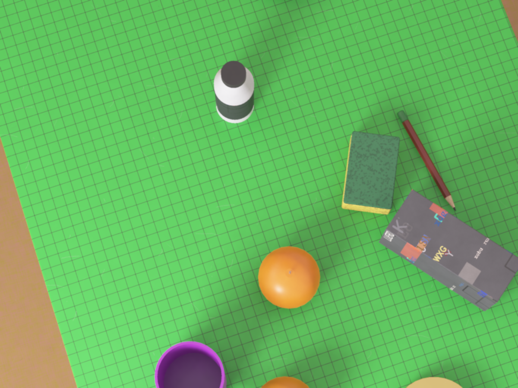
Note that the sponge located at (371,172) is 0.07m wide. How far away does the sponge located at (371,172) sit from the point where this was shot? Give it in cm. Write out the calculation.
Real span = 7.0 cm (given)
Edges: (346, 169), (395, 175)
Span in the image = √((395 - 346)² + (175 - 169)²) = 49 px
Focal length ≈ 1320 px
Distance from the camera = focal length × real span / span in the image = 1320 × 7.0 / 49 = 188.6 cm
